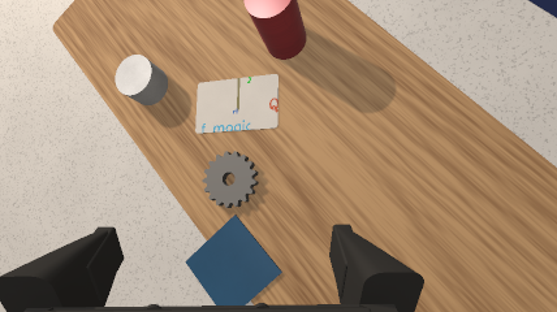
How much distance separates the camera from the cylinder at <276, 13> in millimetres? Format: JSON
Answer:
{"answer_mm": 250}
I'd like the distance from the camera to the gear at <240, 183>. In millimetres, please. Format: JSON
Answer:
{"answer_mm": 288}
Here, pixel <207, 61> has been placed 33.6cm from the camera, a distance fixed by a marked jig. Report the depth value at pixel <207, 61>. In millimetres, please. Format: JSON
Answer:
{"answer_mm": 336}
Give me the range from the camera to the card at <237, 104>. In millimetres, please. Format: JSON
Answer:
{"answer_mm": 316}
